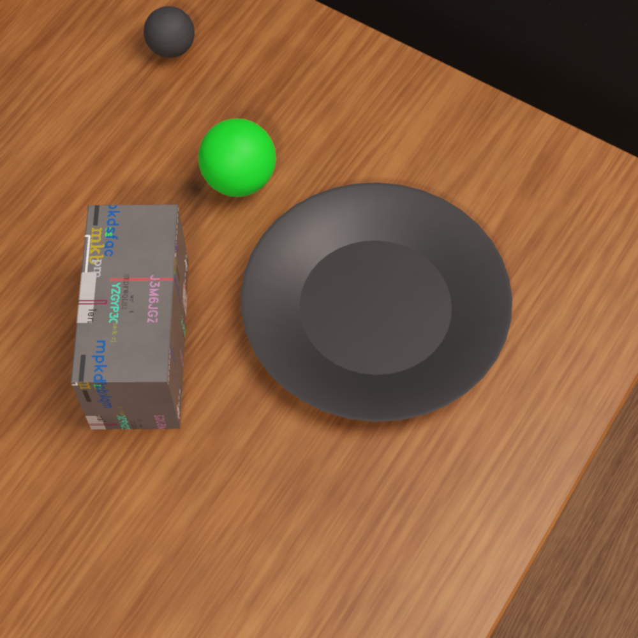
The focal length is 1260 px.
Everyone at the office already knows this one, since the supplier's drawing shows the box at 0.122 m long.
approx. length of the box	0.122 m
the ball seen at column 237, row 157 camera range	0.725 m
